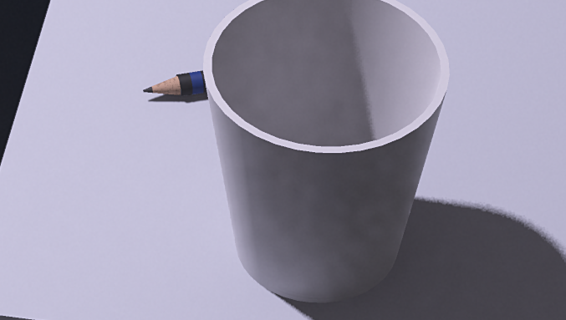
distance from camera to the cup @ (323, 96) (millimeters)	1083
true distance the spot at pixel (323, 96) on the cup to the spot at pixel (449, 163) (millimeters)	67
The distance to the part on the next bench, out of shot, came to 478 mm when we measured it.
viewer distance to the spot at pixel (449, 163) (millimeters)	1122
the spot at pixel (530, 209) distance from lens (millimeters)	1106
